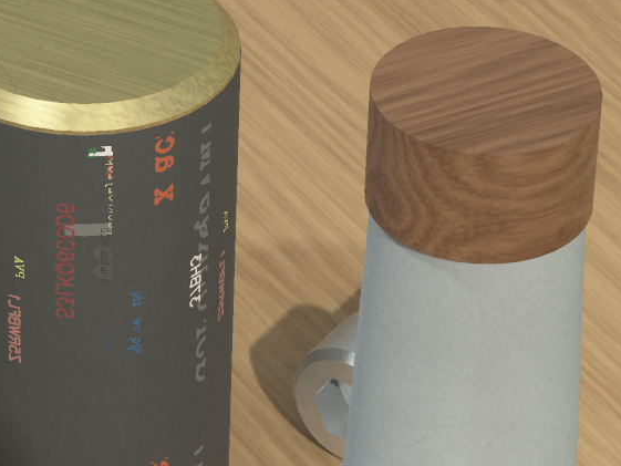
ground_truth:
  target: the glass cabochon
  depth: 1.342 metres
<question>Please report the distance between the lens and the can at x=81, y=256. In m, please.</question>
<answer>0.884 m.</answer>
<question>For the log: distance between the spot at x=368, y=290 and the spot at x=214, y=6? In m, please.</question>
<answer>0.34 m.</answer>
